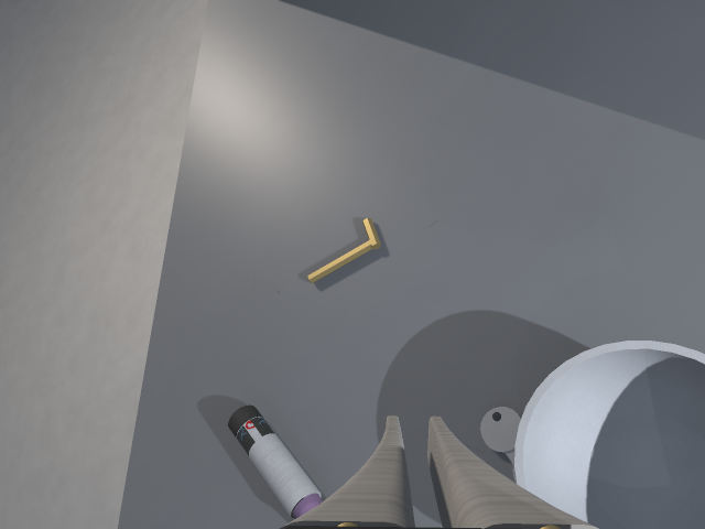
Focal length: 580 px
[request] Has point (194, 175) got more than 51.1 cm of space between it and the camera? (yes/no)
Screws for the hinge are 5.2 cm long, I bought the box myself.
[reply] No
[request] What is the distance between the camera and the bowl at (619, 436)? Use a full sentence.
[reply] The camera depth at the bowl at (619, 436) is 22.2 cm.
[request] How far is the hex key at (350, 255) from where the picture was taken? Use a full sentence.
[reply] The hex key at (350, 255) sits 31.7 cm from the camera.
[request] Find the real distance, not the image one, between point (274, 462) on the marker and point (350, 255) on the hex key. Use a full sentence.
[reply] From point (274, 462) on the marker to point (350, 255) on the hex key it is 11.4 cm.
